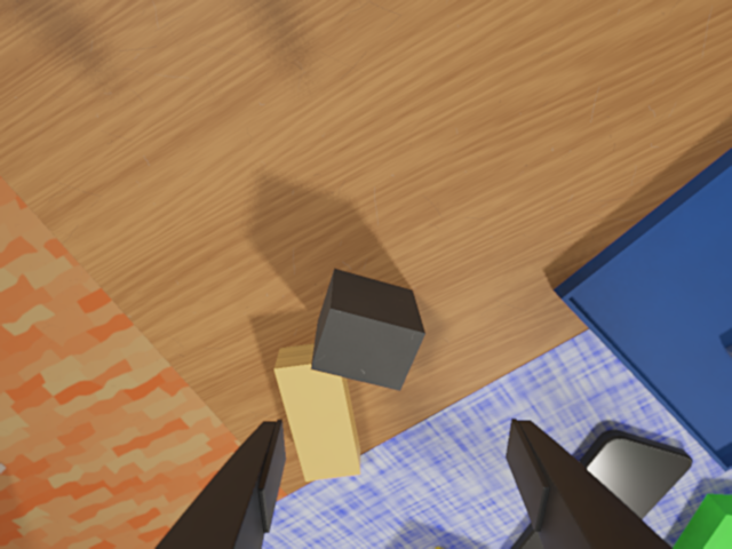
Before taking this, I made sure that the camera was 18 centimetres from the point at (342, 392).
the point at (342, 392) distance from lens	18 centimetres.
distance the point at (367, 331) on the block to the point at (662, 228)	12 centimetres.
